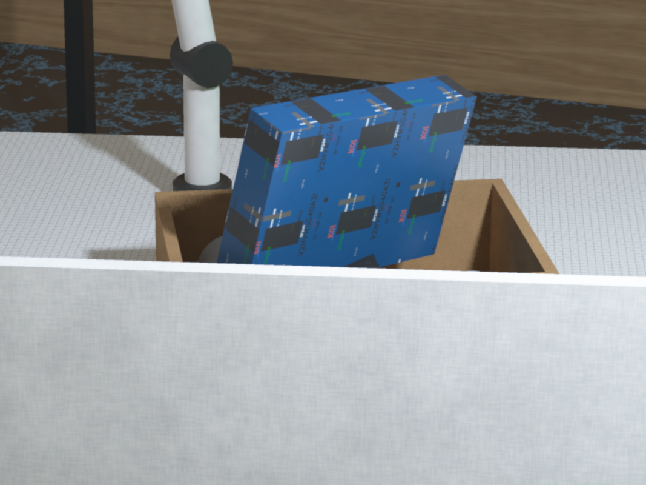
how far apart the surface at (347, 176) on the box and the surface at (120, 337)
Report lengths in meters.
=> 0.5 metres
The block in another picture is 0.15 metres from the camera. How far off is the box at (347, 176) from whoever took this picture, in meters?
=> 2.5 metres
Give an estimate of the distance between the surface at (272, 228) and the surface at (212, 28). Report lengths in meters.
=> 0.5 metres
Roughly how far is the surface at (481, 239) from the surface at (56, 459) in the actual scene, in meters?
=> 0.8 metres
